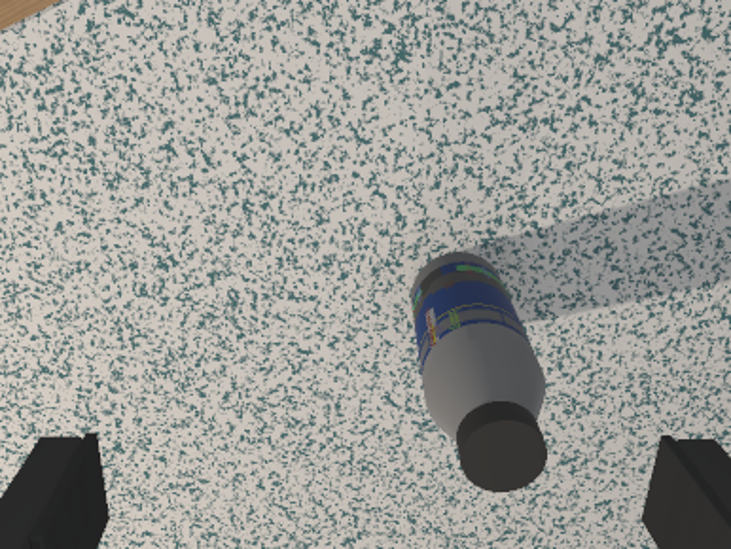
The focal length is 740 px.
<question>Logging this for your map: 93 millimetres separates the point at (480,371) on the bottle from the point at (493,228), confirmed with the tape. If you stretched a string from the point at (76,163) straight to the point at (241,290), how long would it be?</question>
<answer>77 millimetres.</answer>
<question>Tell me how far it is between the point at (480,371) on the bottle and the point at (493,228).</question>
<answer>93 millimetres.</answer>
